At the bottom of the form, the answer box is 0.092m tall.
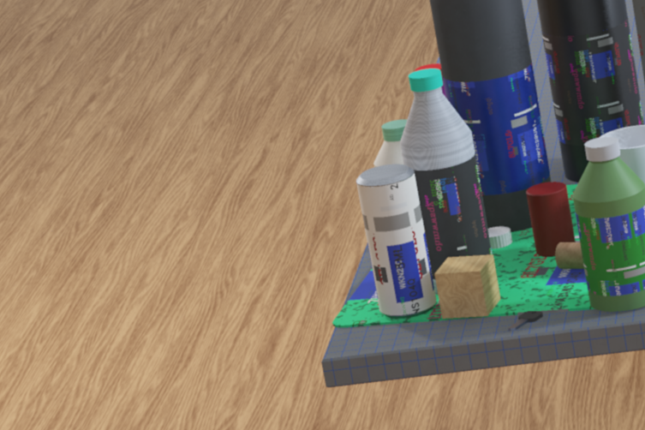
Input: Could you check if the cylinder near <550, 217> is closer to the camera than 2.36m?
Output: No
